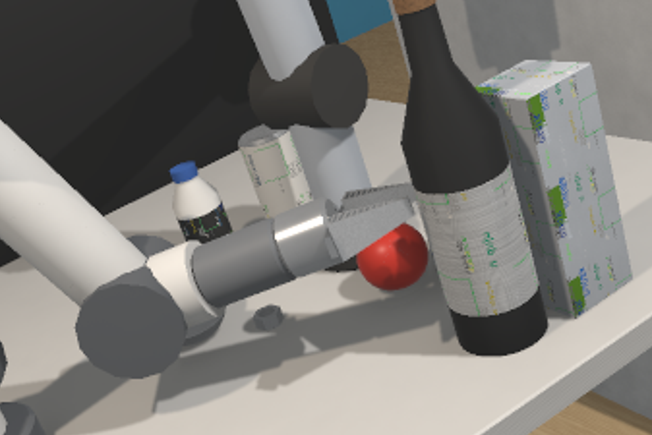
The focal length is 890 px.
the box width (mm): 77
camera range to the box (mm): 691
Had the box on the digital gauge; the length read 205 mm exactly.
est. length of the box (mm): 205
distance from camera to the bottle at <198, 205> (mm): 998
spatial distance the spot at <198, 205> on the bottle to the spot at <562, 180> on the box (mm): 439
